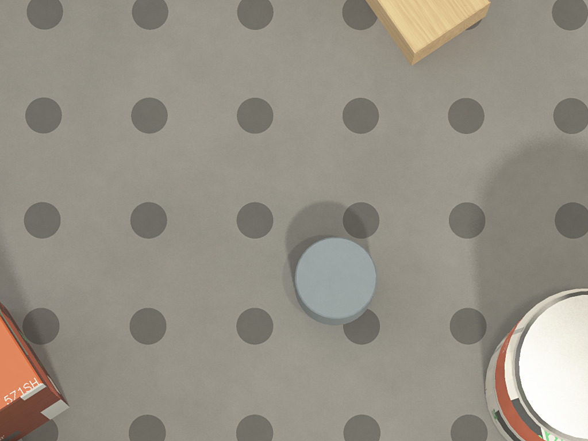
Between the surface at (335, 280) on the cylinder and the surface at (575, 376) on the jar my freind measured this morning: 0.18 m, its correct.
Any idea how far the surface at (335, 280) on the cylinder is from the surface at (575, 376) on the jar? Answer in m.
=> 0.18 m
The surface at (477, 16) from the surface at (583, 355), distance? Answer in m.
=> Approximately 0.25 m
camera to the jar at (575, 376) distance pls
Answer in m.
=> Approximately 1.39 m
